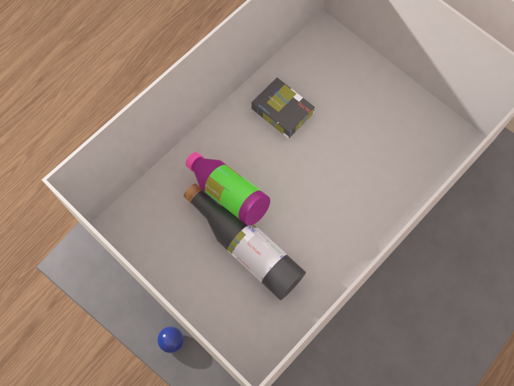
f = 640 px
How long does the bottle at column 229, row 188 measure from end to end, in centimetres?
around 15.9 cm
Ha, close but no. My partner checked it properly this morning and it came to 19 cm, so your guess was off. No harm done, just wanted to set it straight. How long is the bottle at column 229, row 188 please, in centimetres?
19 cm
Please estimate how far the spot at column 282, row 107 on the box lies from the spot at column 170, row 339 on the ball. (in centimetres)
around 51.9 cm
